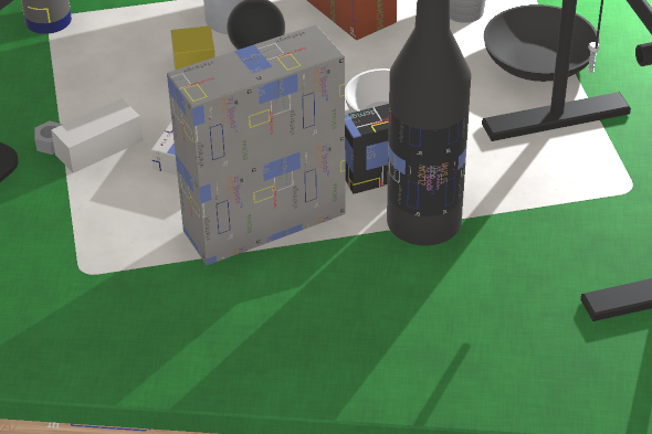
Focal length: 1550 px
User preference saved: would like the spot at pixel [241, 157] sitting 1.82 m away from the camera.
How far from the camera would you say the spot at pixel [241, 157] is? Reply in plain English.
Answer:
About 1.46 m from the camera.
